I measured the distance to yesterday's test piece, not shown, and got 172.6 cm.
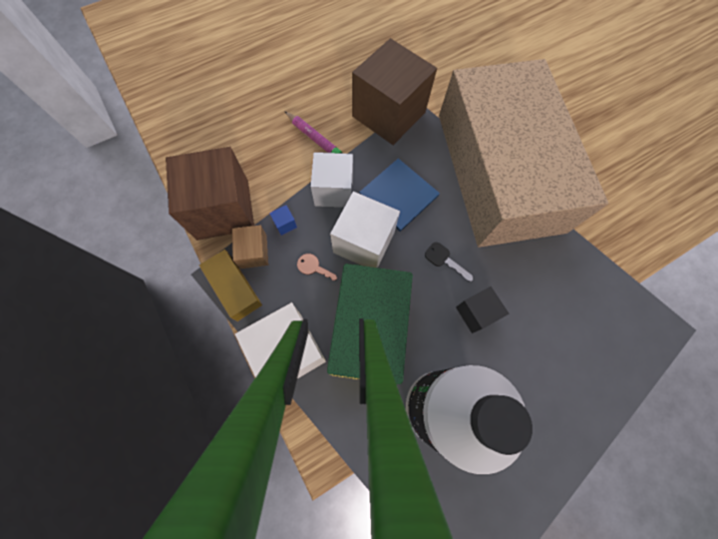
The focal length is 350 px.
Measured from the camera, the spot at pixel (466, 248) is 38 cm away.
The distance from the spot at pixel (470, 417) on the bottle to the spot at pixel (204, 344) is 104.7 cm.
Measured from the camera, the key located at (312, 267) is 36.7 cm away.
